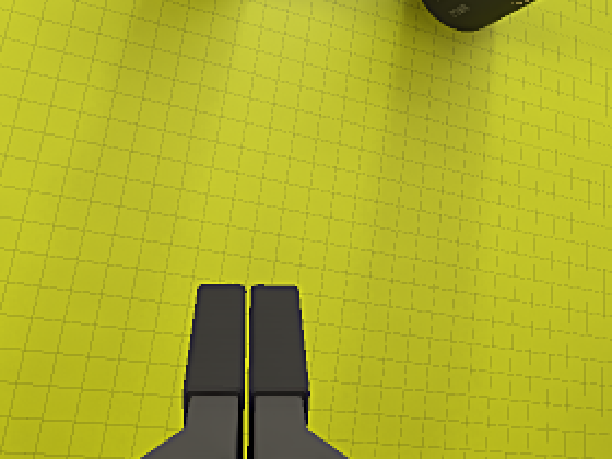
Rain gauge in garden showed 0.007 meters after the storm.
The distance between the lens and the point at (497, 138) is 0.363 meters.
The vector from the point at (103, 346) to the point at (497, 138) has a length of 0.252 meters.
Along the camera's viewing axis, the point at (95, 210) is 0.271 meters out.
